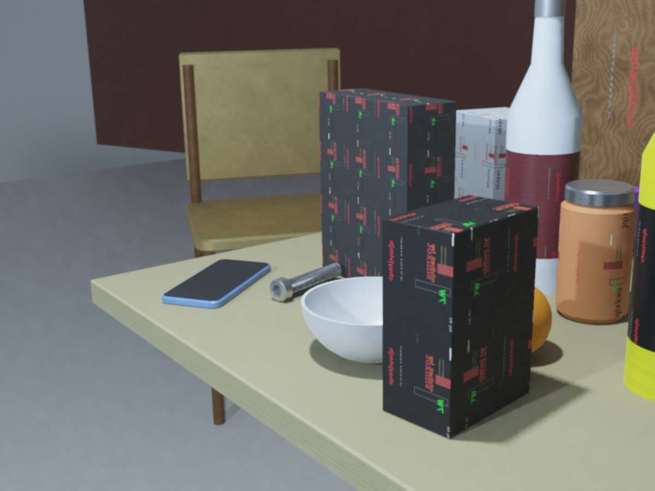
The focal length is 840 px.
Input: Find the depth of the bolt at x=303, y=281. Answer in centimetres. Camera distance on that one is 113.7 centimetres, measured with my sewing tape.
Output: 113.7
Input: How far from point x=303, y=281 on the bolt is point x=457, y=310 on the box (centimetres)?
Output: 43.2
